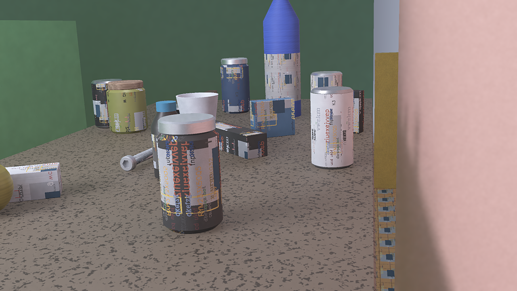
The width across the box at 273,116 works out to 9.2 centimetres.
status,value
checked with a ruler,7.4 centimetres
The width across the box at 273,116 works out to 7.4 centimetres.
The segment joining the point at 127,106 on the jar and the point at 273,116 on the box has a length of 26.5 centimetres.
